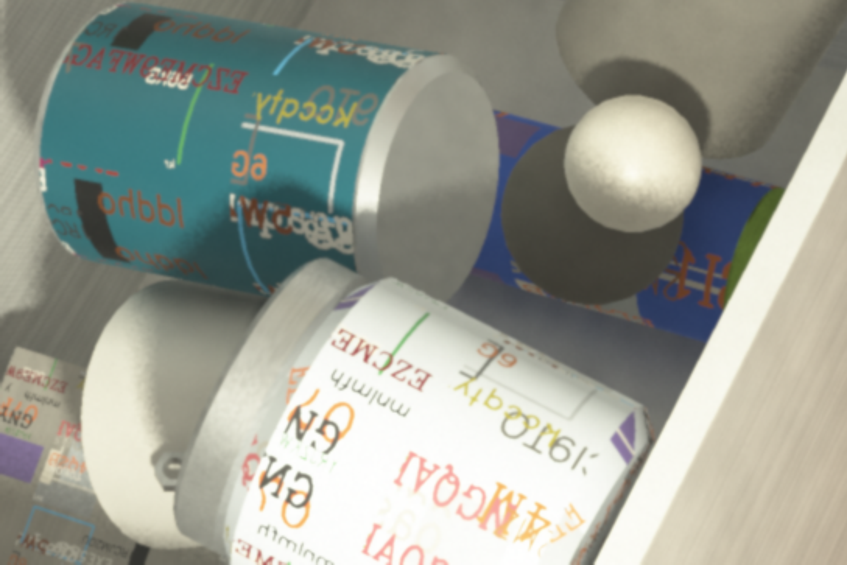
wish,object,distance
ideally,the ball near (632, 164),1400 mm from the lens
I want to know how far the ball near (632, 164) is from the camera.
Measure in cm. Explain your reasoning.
Real size ≈ 3.9 cm
Edge pixels: (585, 115), (680, 211)
Size in the image = √((680 − 585)² + (211 − 115)²) = 135 px
Focal length ≈ 3850 px
Depth = focal length × real size ÷ size in the image = 3850 × 3.9 ÷ 135 = 111.2 cm
